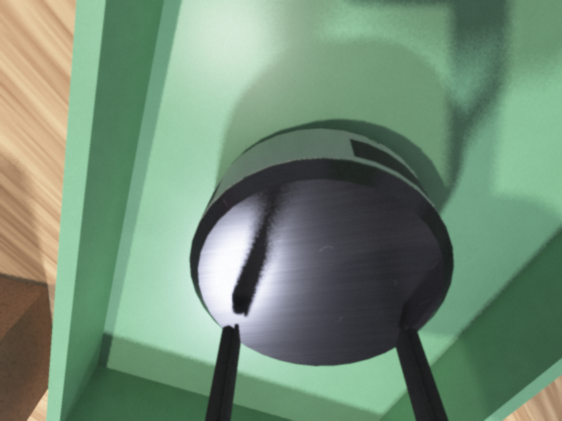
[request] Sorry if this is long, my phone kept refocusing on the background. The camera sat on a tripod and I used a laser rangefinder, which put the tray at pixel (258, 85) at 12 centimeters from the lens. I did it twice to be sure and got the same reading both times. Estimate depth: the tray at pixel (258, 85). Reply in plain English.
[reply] The distance between the lens and the tray at pixel (258, 85) is 12 centimeters.
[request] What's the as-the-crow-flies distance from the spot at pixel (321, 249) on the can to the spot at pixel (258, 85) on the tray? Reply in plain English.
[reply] The straight-line distance between the spot at pixel (321, 249) on the can and the spot at pixel (258, 85) on the tray is 5.7 centimeters.
